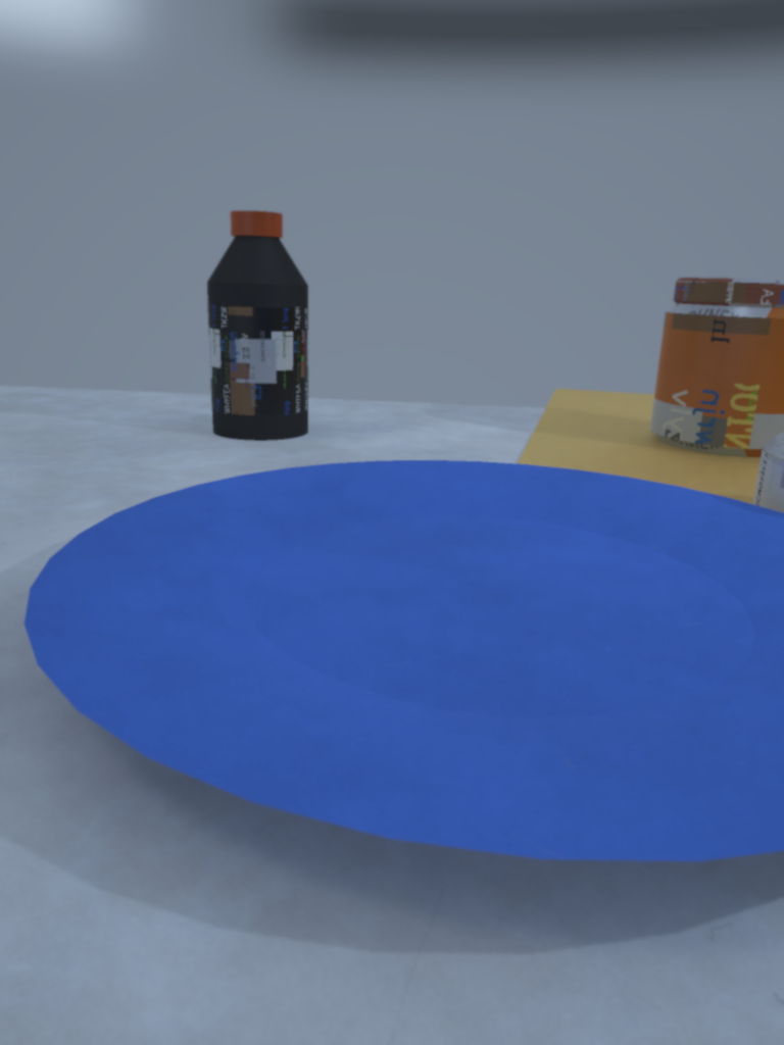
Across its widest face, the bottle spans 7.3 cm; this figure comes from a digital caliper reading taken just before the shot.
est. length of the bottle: 16.4 cm
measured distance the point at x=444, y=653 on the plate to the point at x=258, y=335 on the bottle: 37.9 cm
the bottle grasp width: 7.3 cm
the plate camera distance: 24.2 cm
